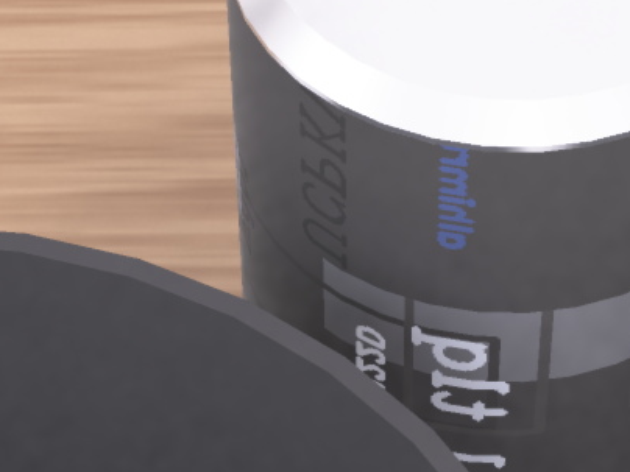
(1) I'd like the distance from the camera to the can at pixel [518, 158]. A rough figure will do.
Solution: Approx. 0.37 metres
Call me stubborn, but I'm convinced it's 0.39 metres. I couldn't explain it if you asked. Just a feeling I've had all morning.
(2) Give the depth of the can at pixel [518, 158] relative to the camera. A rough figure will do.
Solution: Approx. 0.37 metres
